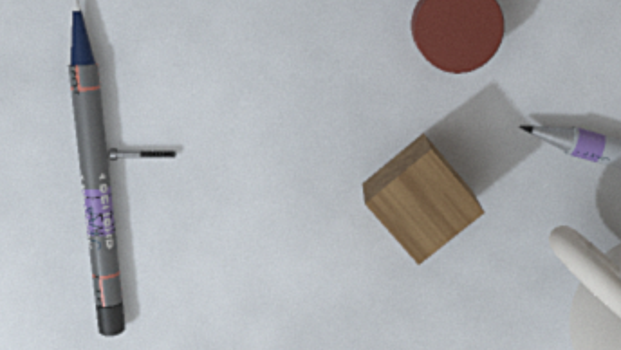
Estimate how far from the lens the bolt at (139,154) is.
37 cm
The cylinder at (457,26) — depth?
34 cm
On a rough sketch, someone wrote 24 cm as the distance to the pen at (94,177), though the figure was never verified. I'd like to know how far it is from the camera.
37 cm
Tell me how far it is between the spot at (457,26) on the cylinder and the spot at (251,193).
10 cm
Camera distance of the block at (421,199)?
35 cm
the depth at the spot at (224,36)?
37 cm
